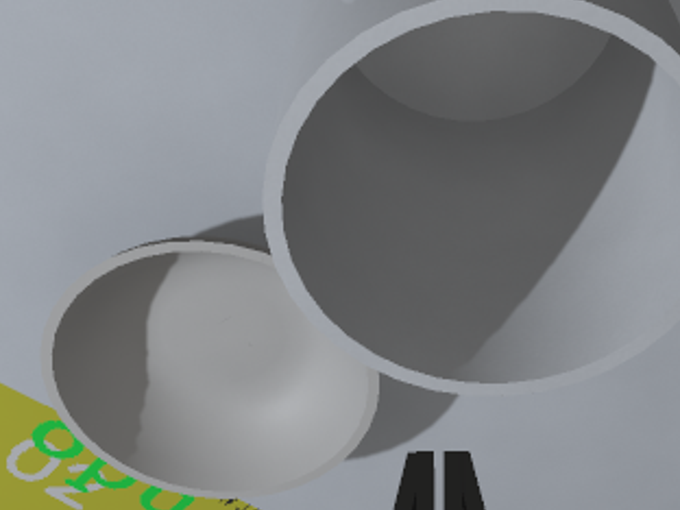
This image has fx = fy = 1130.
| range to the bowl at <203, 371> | 33.1 centimeters. |
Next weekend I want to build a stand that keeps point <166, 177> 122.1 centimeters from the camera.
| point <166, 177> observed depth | 30 centimeters. |
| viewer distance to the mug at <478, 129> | 27.6 centimeters. |
